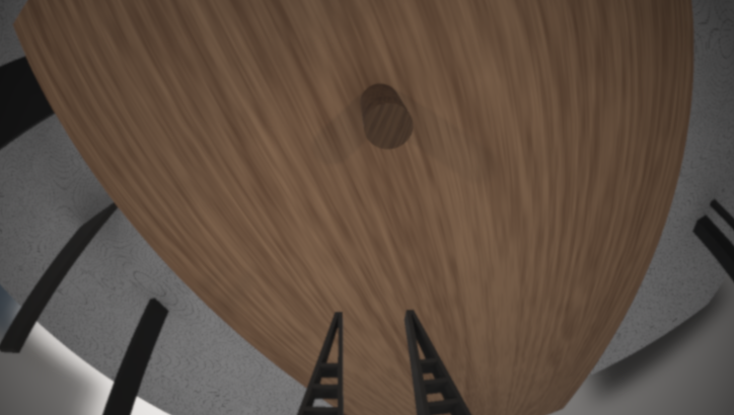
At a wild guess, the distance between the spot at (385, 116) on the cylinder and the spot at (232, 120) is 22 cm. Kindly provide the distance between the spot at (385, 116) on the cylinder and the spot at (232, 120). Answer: 12.4 cm
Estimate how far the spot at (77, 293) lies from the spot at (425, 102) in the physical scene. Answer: 284.1 cm
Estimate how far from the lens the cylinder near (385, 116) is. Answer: 17.1 cm
